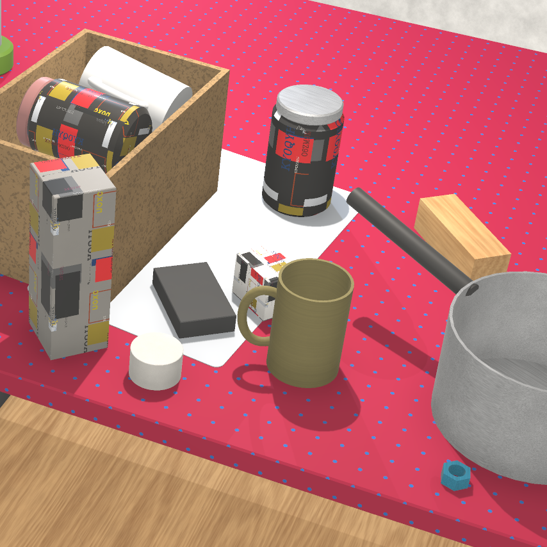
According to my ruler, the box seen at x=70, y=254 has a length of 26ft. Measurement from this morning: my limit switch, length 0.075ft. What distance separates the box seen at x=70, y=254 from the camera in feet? 4.3ft
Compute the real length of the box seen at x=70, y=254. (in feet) I think there's been a mix-up: it looks like 0.7ft, not 26ft.
